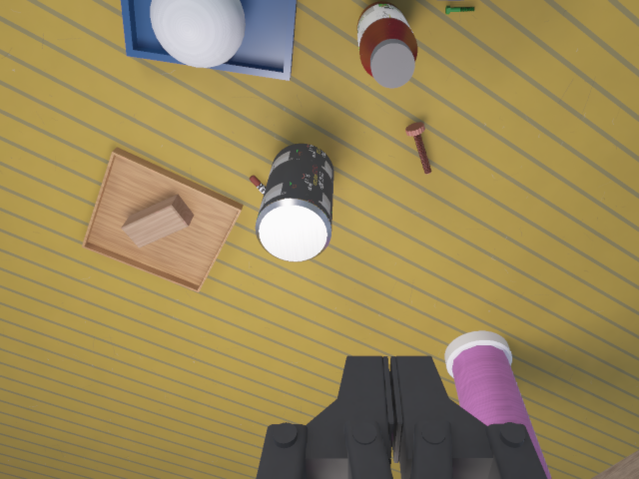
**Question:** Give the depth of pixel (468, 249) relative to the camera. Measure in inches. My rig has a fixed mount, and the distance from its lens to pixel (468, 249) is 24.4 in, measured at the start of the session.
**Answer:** 24.4 in

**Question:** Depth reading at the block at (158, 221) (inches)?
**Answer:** around 22.7 in

